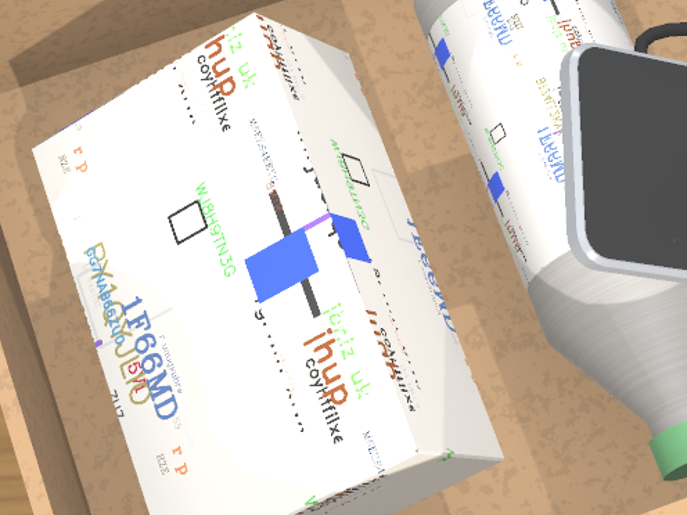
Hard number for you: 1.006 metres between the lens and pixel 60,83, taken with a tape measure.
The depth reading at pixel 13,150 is 0.996 metres.
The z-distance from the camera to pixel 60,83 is 1.006 metres.
